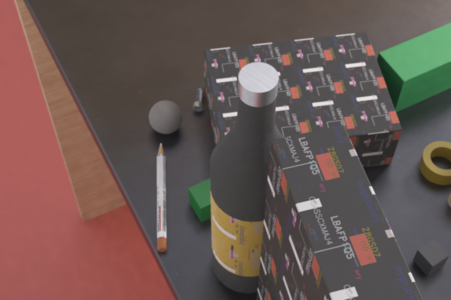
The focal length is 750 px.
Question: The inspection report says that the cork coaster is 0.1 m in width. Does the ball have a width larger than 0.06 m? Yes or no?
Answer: No

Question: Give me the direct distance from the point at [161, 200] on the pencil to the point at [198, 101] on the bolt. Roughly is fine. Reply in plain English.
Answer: Straight-line distance, the point at [161, 200] on the pencil to the point at [198, 101] on the bolt: 0.15 m.

